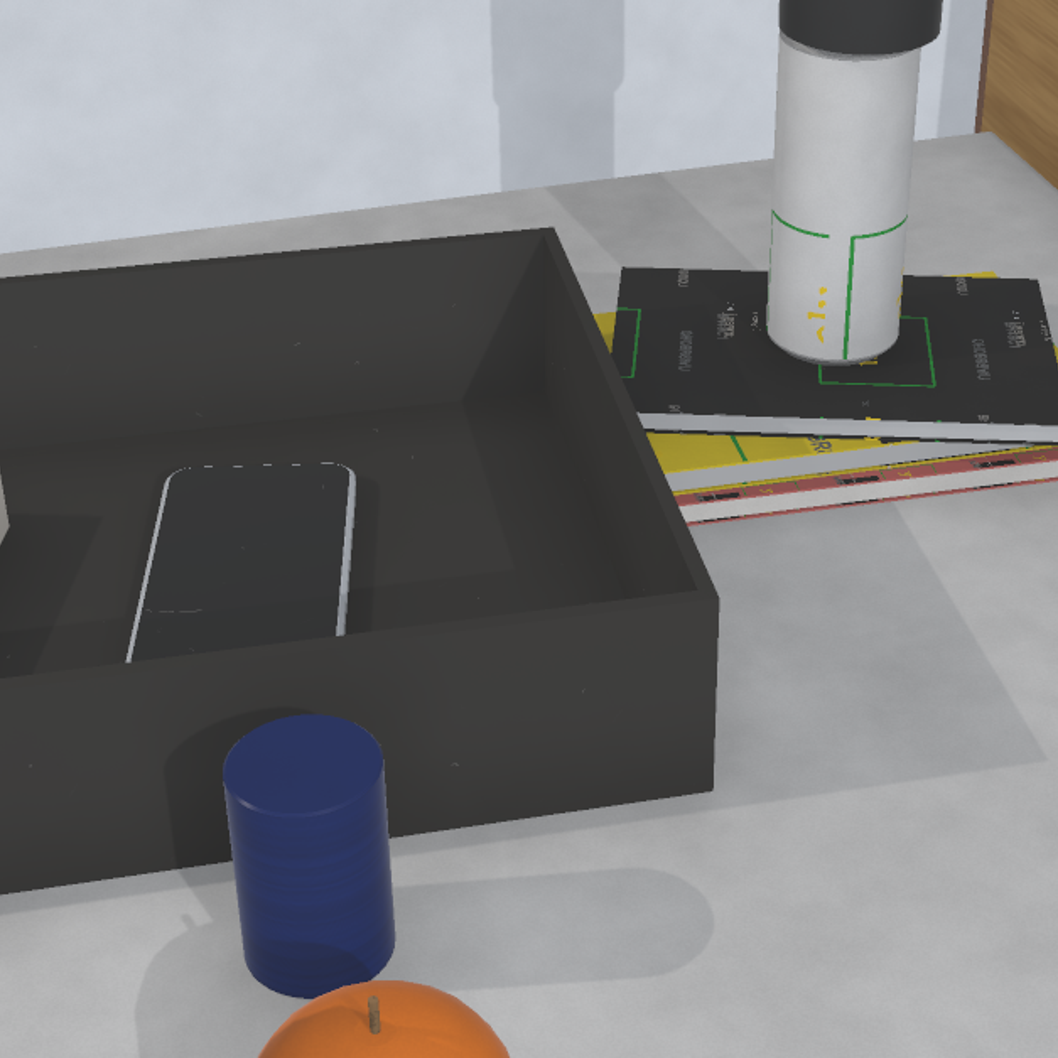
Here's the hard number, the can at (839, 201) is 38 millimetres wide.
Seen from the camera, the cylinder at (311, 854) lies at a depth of 440 millimetres.
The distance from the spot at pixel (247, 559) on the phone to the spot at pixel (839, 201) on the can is 192 millimetres.
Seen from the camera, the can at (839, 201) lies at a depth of 617 millimetres.
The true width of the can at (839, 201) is 38 millimetres.
